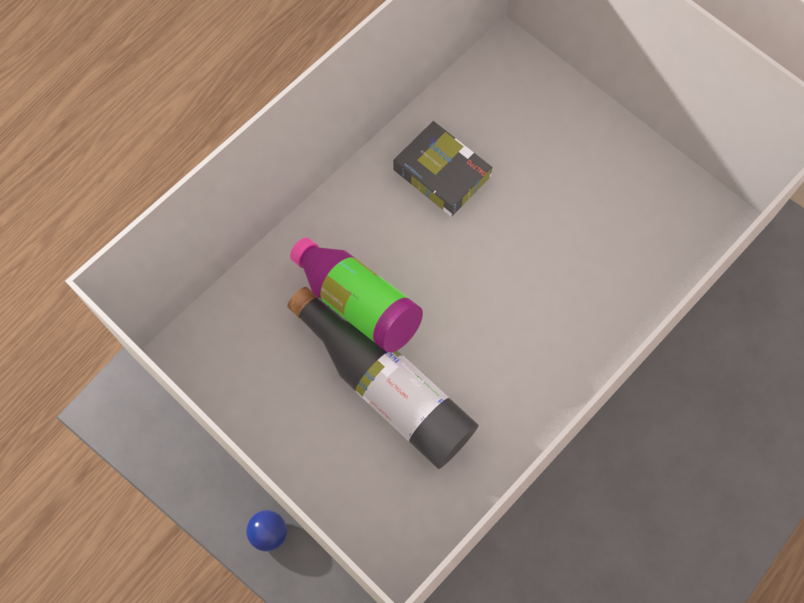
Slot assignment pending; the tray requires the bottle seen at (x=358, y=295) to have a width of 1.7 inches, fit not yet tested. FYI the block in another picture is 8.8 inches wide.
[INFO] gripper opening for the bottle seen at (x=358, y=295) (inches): 2.1
